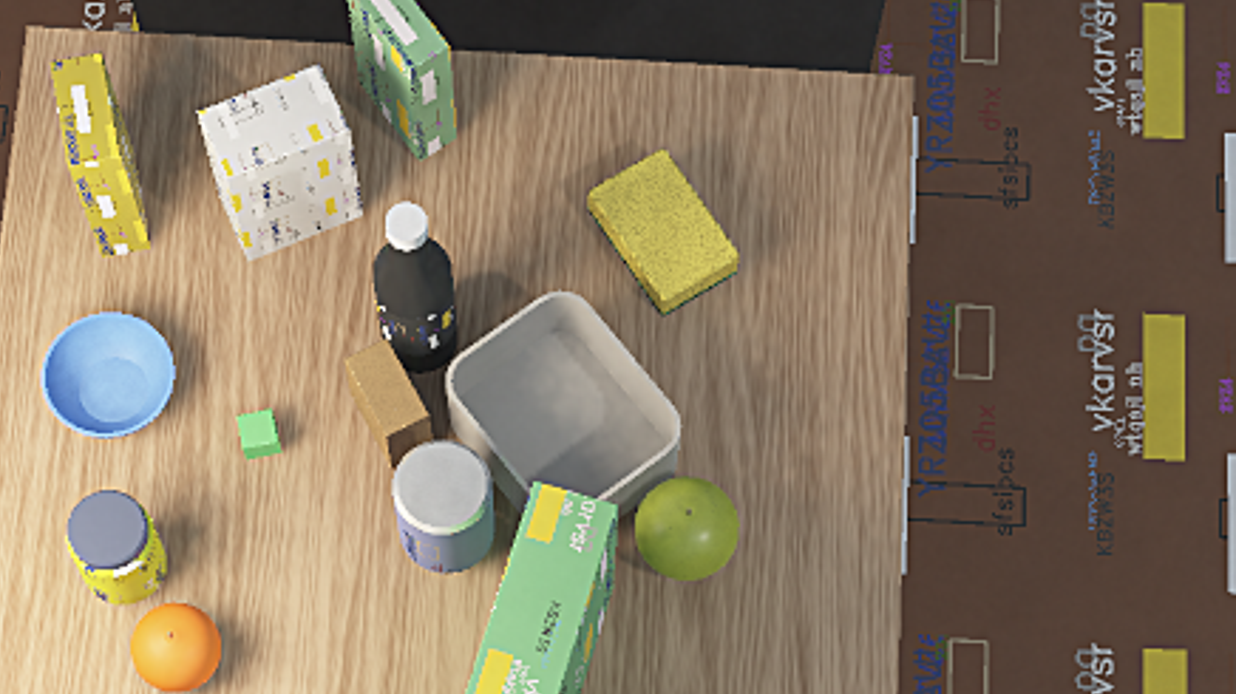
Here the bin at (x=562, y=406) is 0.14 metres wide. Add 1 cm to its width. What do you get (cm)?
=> 15 cm
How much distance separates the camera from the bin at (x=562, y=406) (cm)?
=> 231 cm
